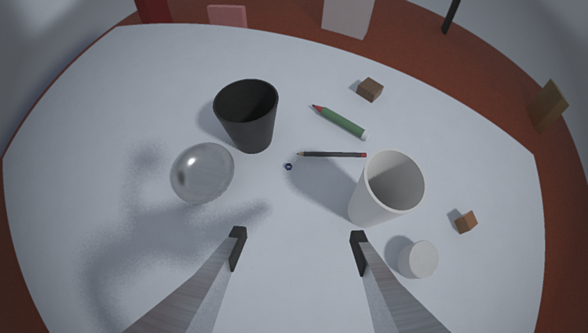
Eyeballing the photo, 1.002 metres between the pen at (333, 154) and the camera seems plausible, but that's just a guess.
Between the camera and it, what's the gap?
0.32 metres
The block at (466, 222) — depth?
0.249 metres
